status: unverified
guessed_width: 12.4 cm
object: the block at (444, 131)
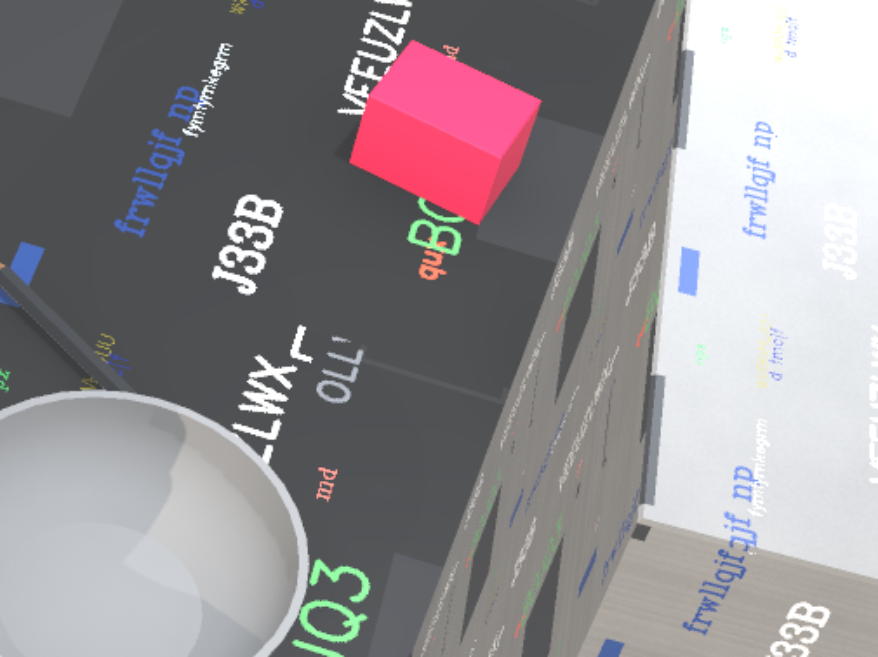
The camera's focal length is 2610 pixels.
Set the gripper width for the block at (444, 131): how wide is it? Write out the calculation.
Distance from the camera ≈ 96.1 cm
Edges: (368, 96), (518, 166)
Apparent span = √((518 − 368)² + (166 − 96)²) = 166 px
Actual span = distance from the camera × apparent span ÷ focal length = 96.1 × 166 ÷ 2610 = 6.1 cm
